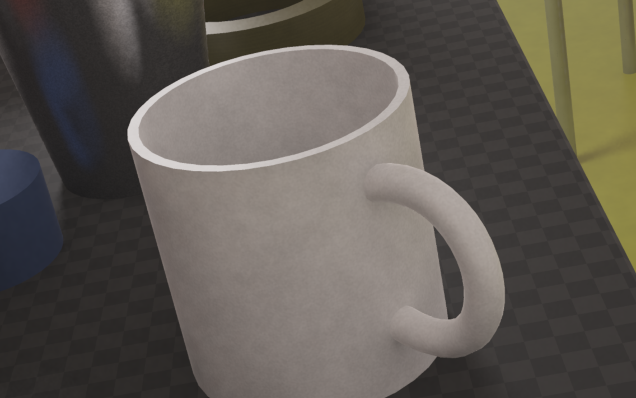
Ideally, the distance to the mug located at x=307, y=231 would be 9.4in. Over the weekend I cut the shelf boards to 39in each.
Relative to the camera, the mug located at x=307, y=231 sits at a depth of 12.6in.
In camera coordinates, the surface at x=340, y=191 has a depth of 12.5in.
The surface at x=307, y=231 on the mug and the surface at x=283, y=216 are 0.3in apart.
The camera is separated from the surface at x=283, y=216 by 12.5in.
